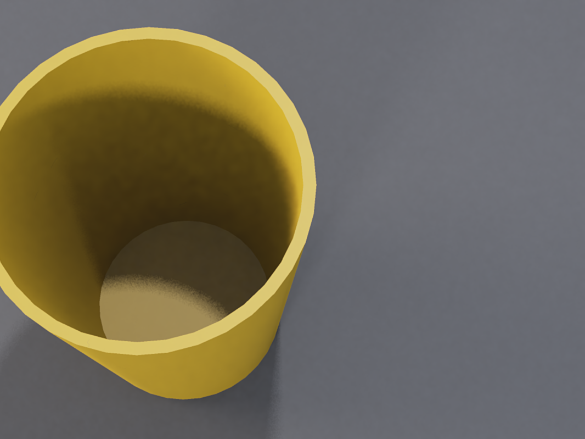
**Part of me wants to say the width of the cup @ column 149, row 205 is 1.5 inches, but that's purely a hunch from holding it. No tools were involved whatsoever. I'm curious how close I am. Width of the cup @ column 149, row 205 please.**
Looks like 3.2 inches.

